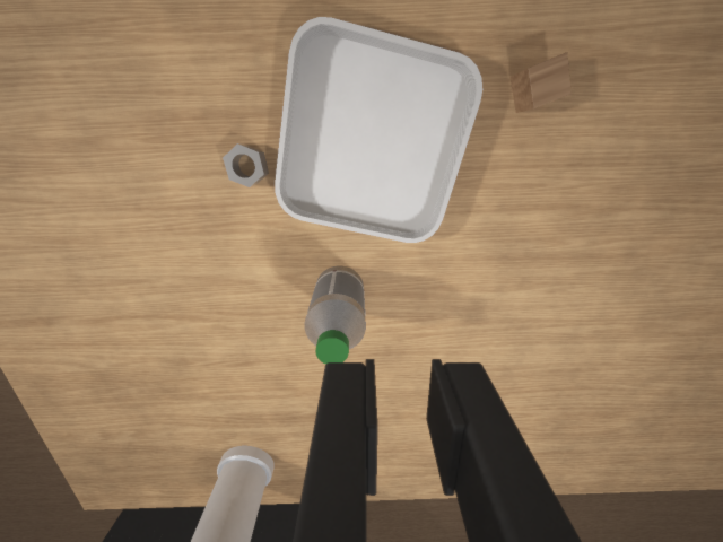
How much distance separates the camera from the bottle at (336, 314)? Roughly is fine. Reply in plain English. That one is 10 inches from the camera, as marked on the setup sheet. The camera is separated from the bottle at (336, 314) by 10 inches.
